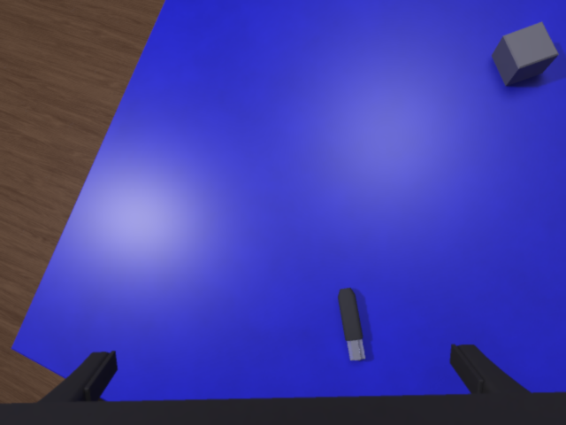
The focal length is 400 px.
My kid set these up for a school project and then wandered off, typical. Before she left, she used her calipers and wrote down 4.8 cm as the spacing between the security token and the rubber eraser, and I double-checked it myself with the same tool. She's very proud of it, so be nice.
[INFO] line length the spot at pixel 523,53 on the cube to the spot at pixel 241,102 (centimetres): 23.4
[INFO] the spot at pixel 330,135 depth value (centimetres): 35.1
